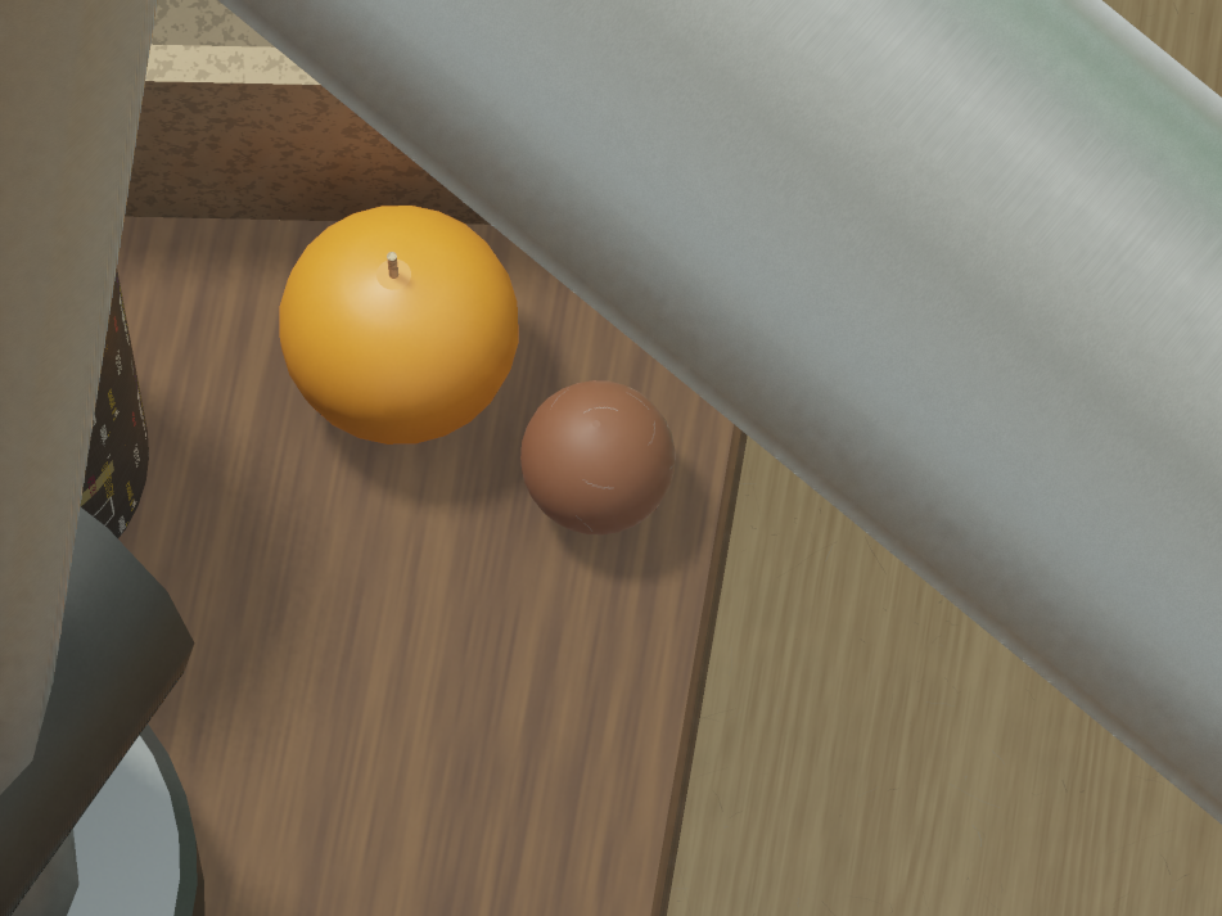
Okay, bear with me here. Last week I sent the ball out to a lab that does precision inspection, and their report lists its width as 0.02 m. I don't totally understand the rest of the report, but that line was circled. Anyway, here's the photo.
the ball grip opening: 0.02 m.
